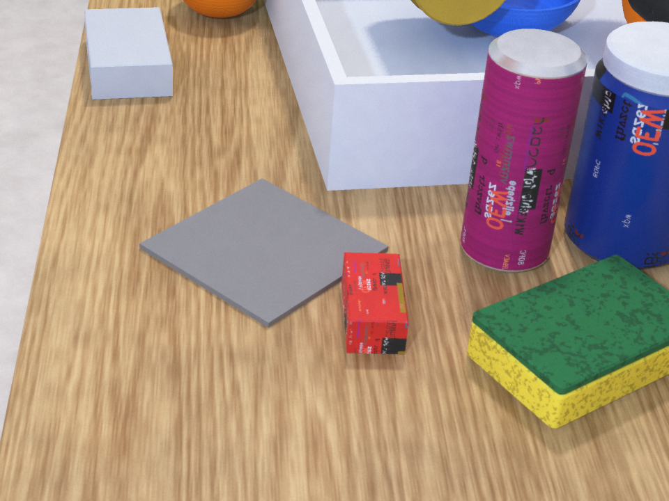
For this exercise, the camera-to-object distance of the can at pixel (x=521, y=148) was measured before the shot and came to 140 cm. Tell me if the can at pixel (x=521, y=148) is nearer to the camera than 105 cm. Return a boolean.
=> false
